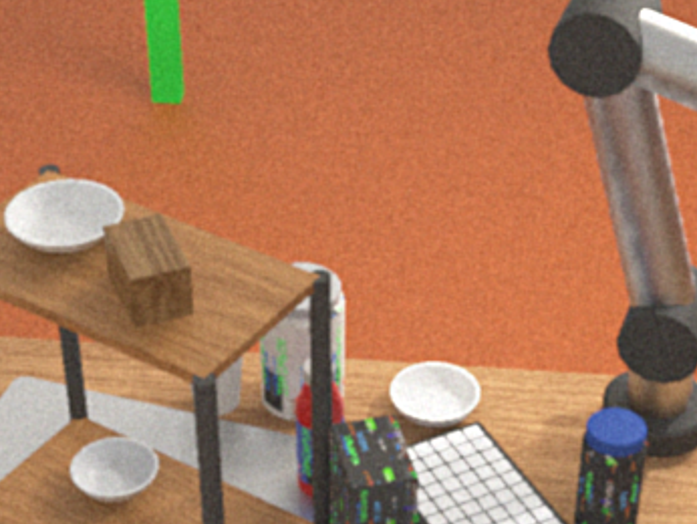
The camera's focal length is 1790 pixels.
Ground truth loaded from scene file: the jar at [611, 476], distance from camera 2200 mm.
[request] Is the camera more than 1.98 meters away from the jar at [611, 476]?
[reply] yes
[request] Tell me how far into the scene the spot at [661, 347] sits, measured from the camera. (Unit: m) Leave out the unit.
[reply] 2.31
